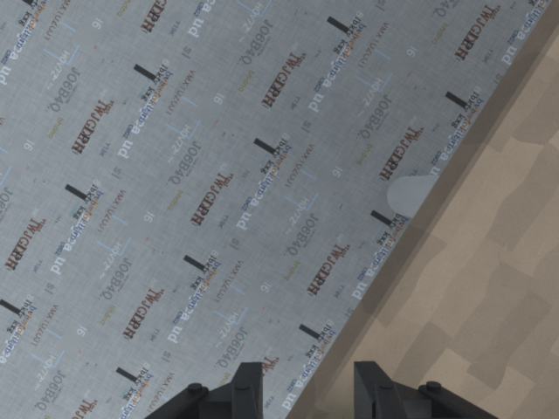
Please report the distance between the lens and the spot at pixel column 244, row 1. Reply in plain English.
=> I'd estimate 35.4 inches.
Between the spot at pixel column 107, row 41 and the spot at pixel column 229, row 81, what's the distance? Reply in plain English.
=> I get 11.2 inches.
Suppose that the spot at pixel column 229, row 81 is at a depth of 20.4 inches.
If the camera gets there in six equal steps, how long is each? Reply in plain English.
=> That would be 3.4 inches.
